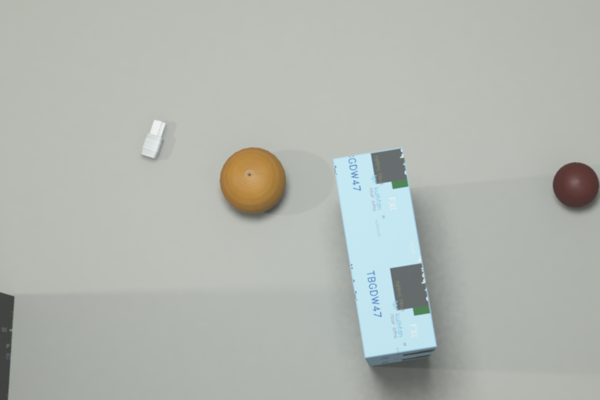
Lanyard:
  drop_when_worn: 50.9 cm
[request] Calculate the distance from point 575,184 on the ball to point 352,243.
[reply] 26.5 cm.
